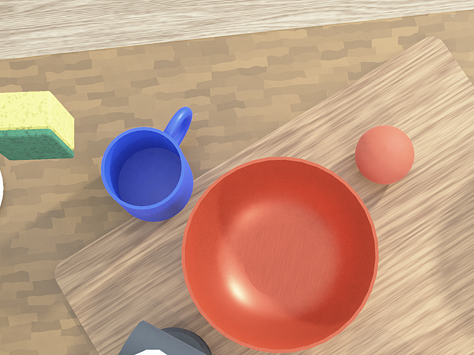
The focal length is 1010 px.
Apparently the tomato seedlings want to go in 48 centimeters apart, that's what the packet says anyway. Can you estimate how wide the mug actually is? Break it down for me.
Depth ≈ 91.7 cm
Edge pixels: (101, 165), (188, 163)
Size in the image = √((188 − 101)² + (165 − 163)²) = 87 px
Actual size = depth × size in the image / focal length = 91.7 × 87 / 1010 = 7.9 cm
